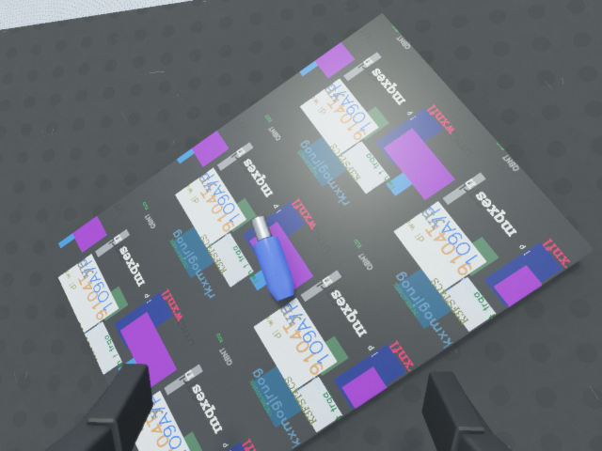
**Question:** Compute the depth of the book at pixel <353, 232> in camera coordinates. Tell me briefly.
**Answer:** Approximately 187 mm.

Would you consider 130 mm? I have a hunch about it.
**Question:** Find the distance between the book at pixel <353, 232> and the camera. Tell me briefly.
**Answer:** 187 mm, roughly.

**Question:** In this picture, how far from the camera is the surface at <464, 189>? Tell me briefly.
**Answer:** It's about 181 mm away.

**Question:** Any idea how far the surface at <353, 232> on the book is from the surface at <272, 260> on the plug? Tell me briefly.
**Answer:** About 46 mm.

